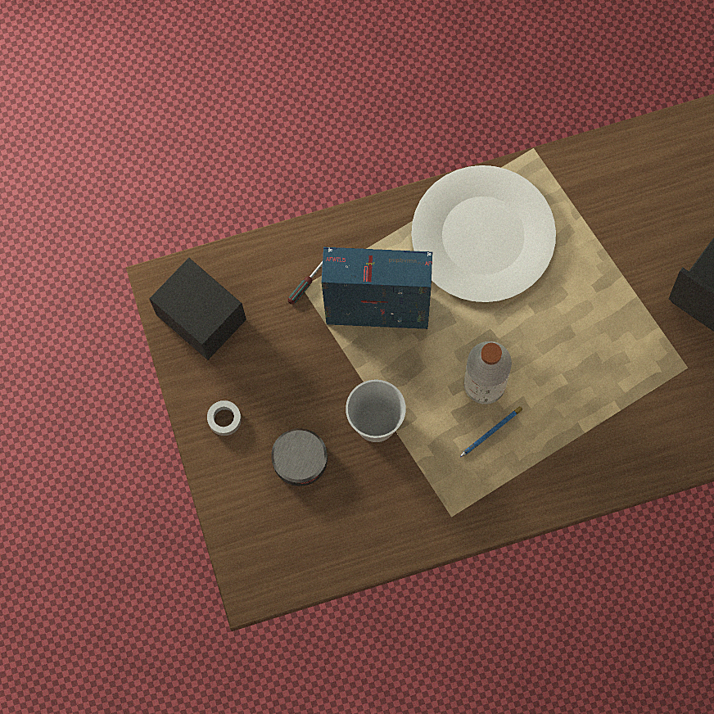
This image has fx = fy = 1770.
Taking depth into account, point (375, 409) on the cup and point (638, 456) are 41 cm apart.
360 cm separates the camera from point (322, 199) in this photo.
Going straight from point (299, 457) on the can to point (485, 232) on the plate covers 48 cm.
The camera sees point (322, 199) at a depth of 360 cm.
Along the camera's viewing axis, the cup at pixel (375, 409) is 277 cm out.
